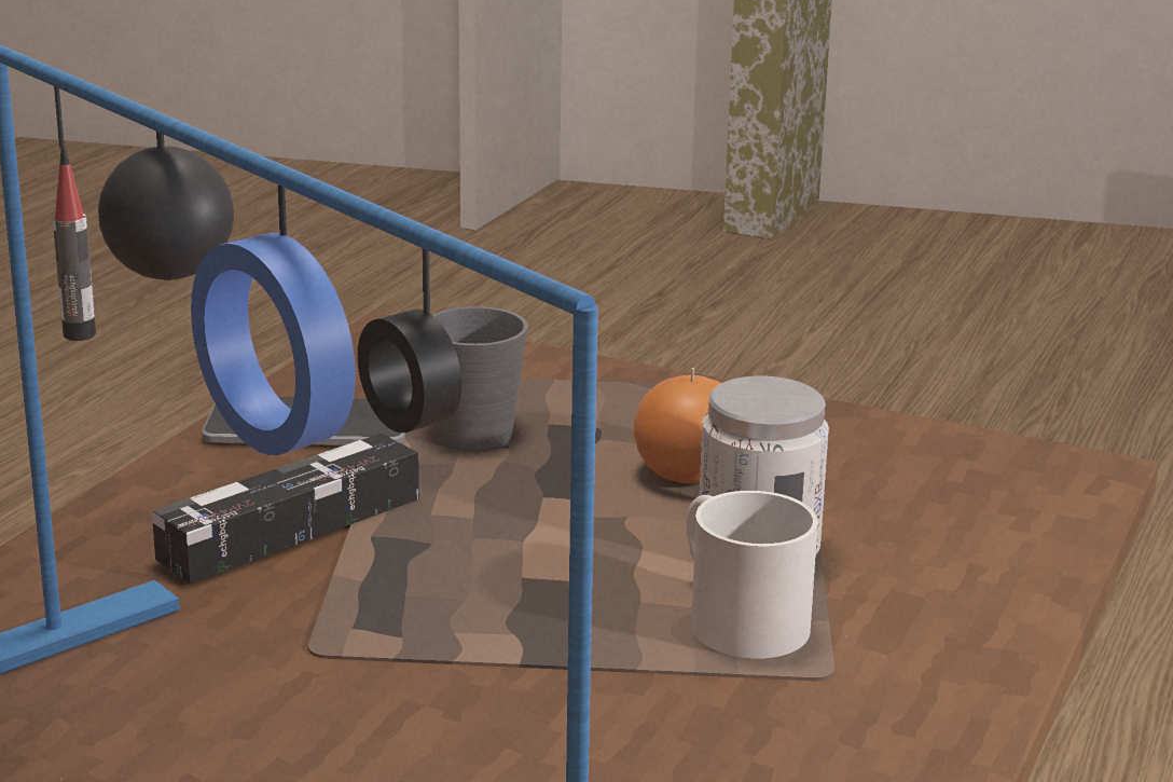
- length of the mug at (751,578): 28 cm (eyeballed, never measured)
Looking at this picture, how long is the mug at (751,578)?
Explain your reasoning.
Depth ≈ 124.2 cm
Edges: (751, 491), (751, 657)
Size in the image = 657 - 491 = 166 px
Focal length ≈ 1970 px
Actual size = depth · size in the image / focal length = 124.2 · 166 / 1970 = 10.5 cm
